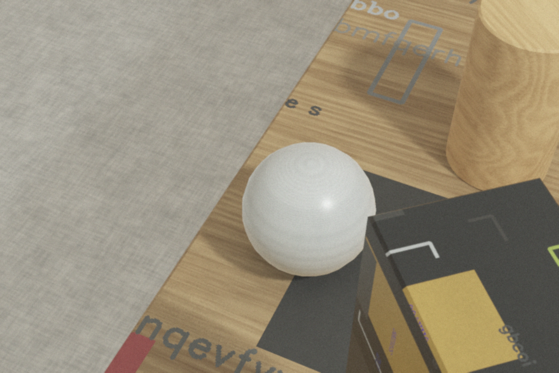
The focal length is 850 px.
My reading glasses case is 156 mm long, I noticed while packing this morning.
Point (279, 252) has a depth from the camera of 343 mm.
